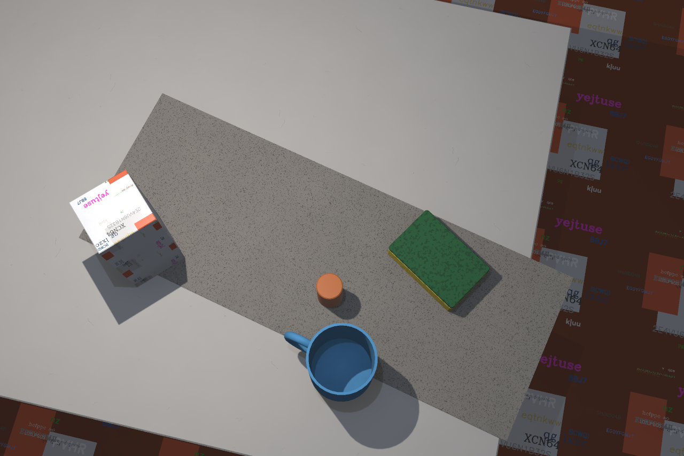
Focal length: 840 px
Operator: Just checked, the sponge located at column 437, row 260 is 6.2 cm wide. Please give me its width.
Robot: 6.2 cm
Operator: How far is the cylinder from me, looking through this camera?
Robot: Approximately 82.6 cm
